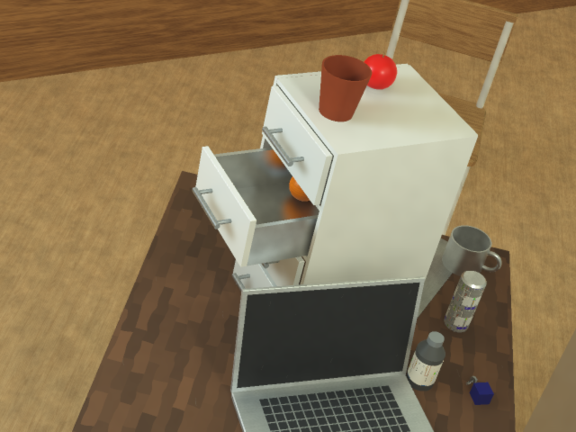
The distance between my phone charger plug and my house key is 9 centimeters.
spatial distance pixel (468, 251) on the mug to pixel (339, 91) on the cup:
67 centimeters
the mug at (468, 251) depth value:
224 centimeters
